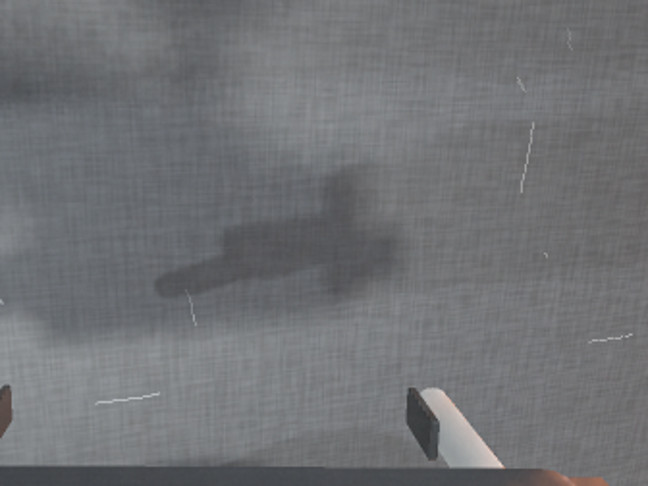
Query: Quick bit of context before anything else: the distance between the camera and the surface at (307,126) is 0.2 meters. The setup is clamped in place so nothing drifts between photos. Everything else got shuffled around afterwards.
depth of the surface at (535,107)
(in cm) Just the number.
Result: 24
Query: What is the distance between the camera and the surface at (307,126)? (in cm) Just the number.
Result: 20
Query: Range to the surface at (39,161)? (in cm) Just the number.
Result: 16.2
